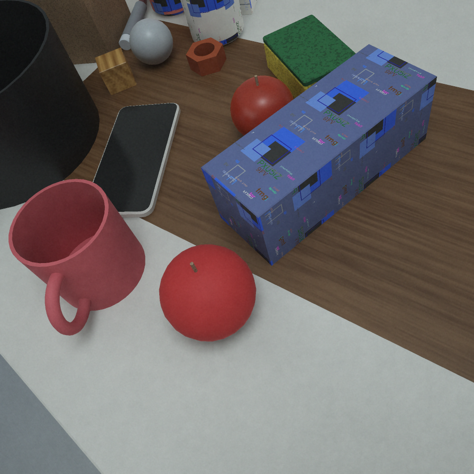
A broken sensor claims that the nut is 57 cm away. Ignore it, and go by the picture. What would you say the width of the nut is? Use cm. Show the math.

Distance from the camera ≈ 53.6 cm
Edge pixels: (188, 62), (224, 51)
Apparent size = sqrt((224 - 188)^2 + (62 - 51)^2) = 38 px
Focal length ≈ 460 px
Actual size = distance from the camera * apparent size / focal length = 53.6 * 38 / 460 = 4.4 cm
